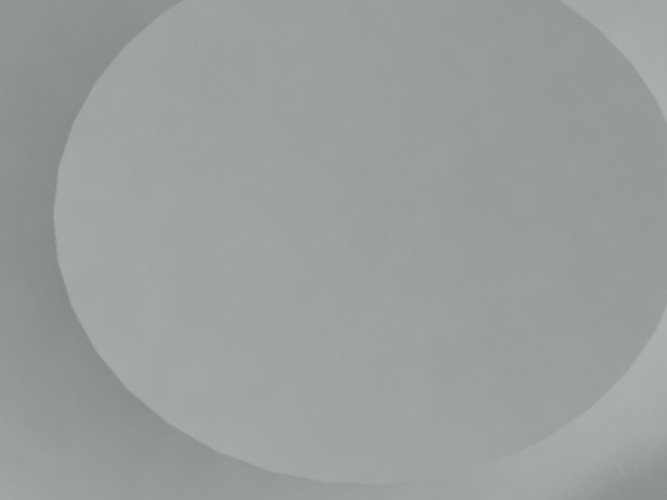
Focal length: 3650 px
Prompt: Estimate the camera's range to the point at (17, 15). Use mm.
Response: 808

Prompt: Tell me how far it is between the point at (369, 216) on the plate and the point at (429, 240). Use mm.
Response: 14

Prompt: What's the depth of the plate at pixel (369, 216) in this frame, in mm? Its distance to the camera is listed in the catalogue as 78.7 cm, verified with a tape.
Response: 787

